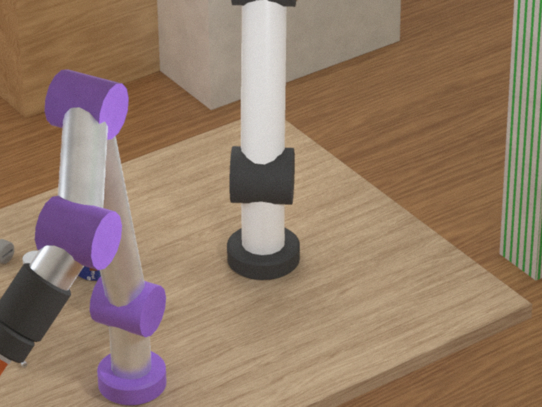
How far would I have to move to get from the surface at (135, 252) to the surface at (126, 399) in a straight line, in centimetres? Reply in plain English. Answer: The straight-line distance between the surface at (135, 252) and the surface at (126, 399) is 25 cm.
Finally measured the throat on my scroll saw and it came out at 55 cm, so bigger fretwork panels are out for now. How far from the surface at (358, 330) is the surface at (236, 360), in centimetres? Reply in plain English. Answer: Between the surface at (236, 360) and the surface at (358, 330), the distance is 20 cm.
